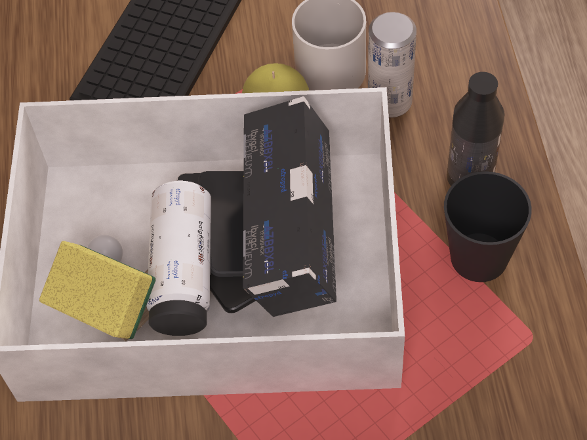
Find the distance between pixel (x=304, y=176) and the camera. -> 118.5cm
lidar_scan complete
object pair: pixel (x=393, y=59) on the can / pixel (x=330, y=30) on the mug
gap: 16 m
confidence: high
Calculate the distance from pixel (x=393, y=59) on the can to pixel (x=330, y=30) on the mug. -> About 16cm, going by the photo. Is 16 m a typo?
